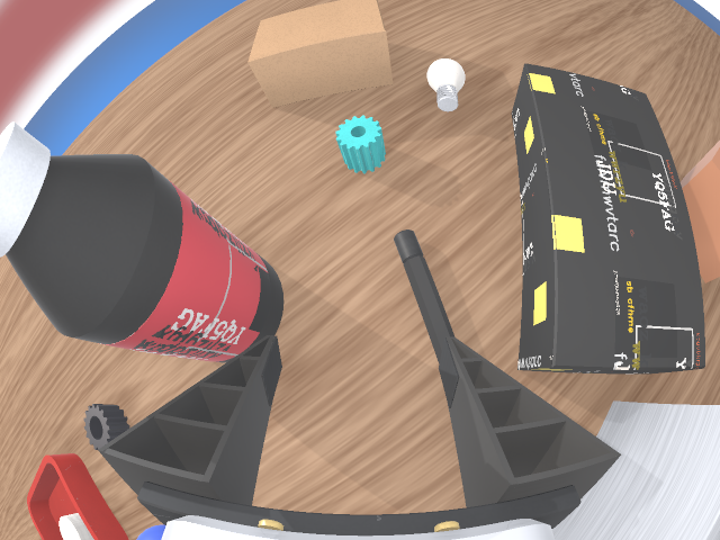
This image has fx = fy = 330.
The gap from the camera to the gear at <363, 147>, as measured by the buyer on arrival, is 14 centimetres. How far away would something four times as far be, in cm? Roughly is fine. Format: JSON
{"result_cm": 56}
